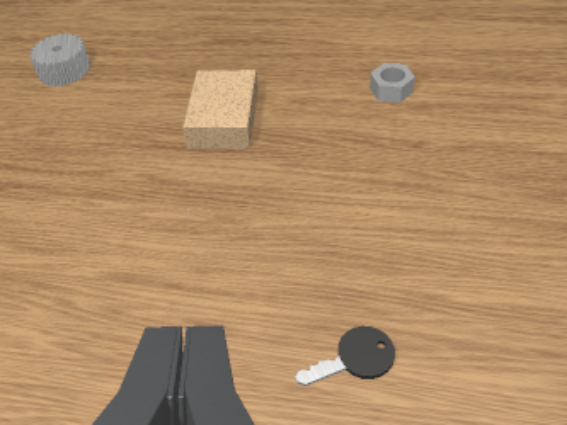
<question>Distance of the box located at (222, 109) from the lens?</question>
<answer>16.8in</answer>
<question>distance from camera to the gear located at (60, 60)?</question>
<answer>18.7in</answer>
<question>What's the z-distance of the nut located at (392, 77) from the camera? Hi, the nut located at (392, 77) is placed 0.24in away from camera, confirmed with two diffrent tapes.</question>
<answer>About 18.2in, going by the photo. Is 0.24in a typo?</answer>
